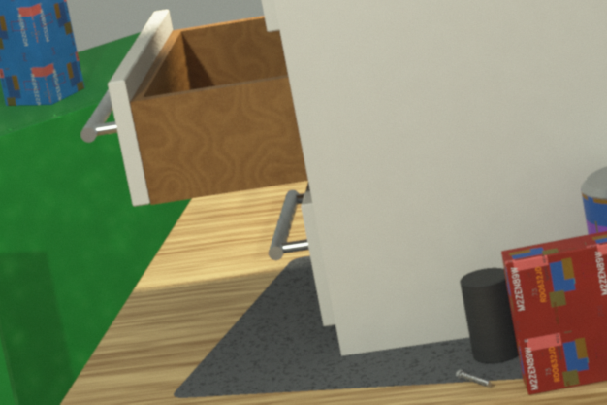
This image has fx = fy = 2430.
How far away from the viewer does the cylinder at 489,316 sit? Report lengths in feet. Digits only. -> 5.3
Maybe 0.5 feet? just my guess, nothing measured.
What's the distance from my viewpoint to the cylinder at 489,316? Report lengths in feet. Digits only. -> 5.3
